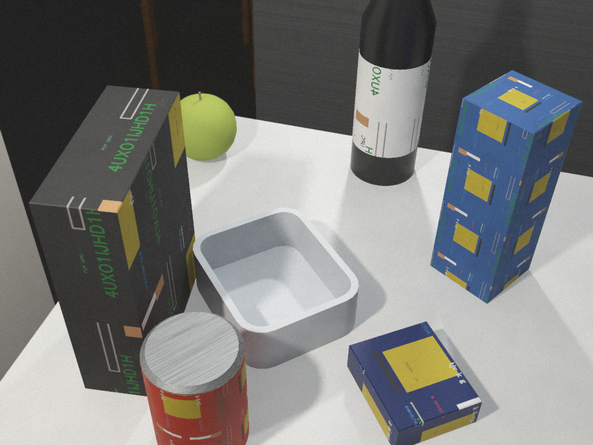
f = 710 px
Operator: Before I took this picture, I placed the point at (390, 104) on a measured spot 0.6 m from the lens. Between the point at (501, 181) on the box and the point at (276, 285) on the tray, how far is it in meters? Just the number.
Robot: 0.19
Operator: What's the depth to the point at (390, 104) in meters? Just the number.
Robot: 0.6
